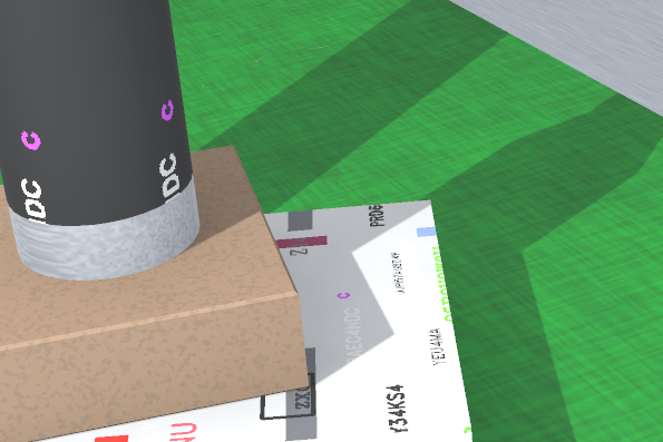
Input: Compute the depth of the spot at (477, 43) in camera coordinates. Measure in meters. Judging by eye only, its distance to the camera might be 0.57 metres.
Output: 0.649
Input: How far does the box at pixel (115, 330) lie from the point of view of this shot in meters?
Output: 0.337
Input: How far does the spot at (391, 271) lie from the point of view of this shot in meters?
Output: 0.404
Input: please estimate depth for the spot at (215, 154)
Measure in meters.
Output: 0.416
